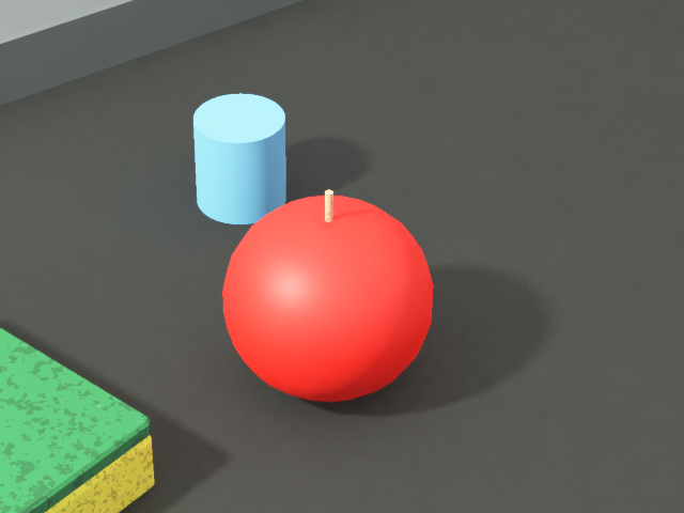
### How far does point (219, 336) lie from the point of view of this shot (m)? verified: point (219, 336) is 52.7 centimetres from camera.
0.527 m from the camera.

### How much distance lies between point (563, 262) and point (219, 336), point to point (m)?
It comes to 0.111 m.

